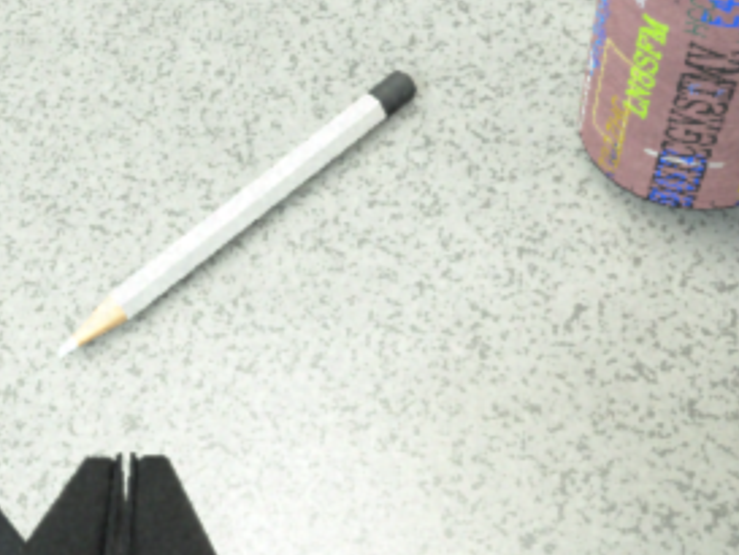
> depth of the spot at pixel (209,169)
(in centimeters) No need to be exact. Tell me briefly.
Maybe 28 centimetres.
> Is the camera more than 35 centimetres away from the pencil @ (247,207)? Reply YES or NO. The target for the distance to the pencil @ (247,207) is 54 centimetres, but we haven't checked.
NO
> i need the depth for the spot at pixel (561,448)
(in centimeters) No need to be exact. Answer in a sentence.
I'd say 23 centimetres.
